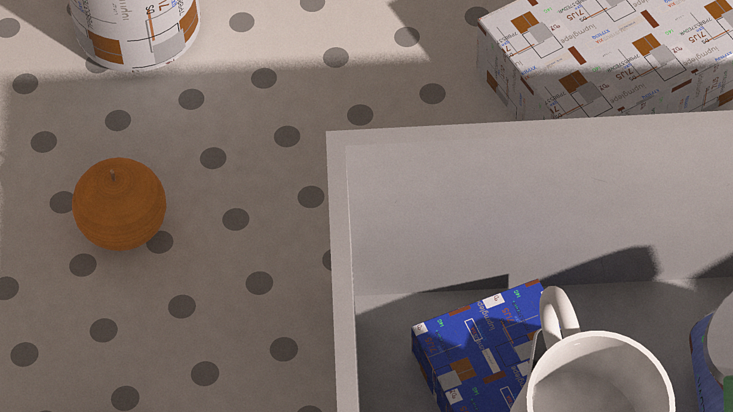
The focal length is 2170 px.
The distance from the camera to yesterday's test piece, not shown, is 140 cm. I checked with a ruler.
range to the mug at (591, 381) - 123 cm
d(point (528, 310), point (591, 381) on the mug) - 11 cm
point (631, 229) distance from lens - 133 cm
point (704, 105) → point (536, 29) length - 12 cm
